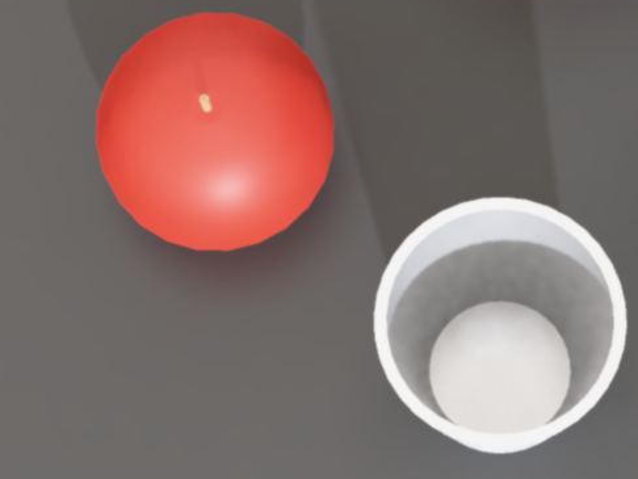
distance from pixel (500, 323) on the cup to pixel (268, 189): 0.084 metres.
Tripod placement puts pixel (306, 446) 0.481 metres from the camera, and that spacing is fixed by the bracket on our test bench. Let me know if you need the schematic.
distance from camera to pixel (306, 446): 0.481 metres.
